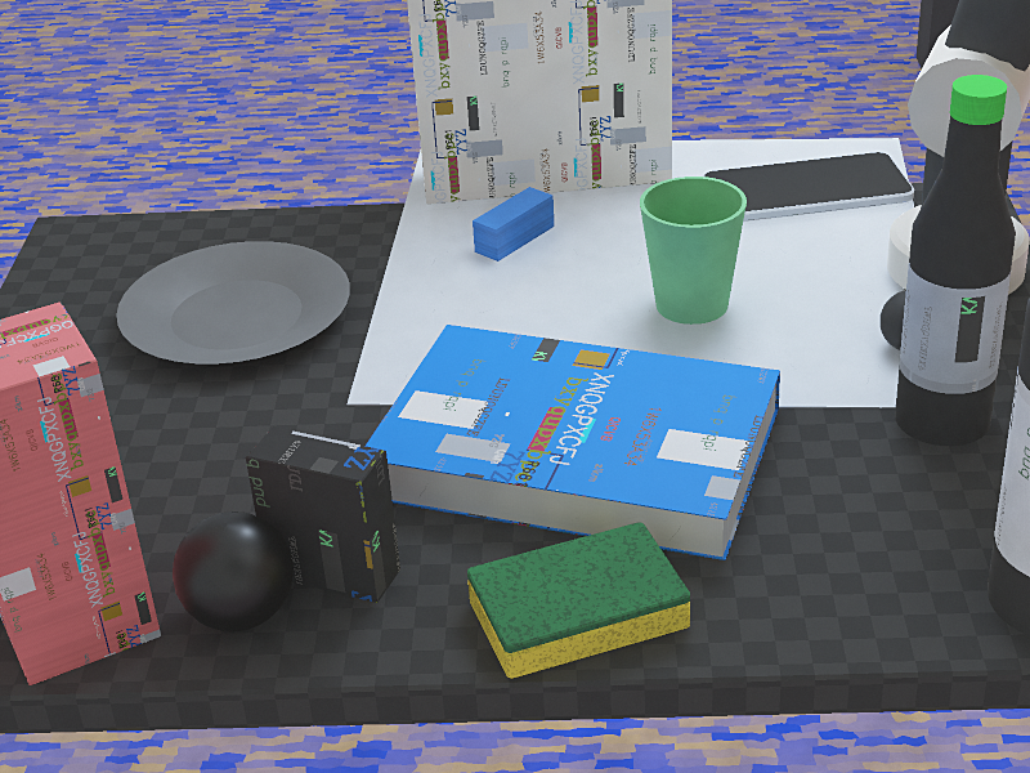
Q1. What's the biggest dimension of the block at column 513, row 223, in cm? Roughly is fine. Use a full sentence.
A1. The overall length of the block at column 513, row 223 works out to 7 cm.

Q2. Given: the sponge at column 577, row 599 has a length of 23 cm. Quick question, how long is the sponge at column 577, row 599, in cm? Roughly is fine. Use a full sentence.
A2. The span of the sponge at column 577, row 599 along its longest direction is 23 cm.

